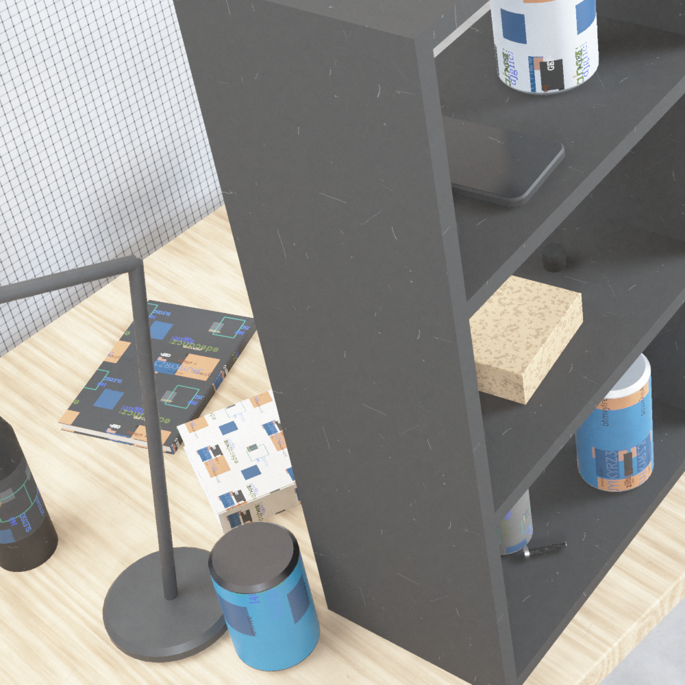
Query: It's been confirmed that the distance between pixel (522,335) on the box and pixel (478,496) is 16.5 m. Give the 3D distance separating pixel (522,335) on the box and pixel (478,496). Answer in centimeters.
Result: About 16.5 cm, going by the photo. Is 16.5 m a typo?
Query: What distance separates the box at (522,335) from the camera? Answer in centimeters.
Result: approx. 118.1 cm
